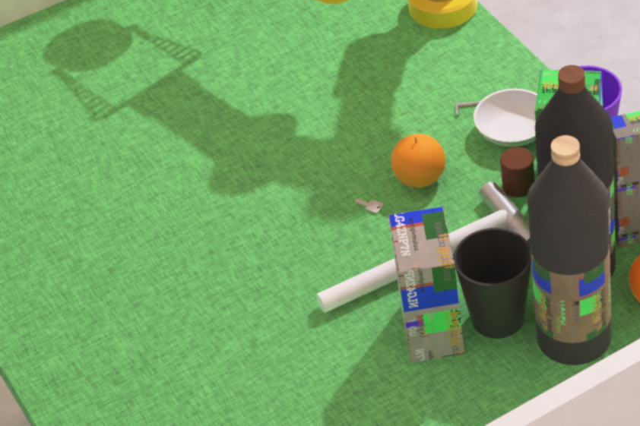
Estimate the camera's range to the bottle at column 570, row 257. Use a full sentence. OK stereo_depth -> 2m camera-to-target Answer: The distance between the lens and the bottle at column 570, row 257 is 2m.
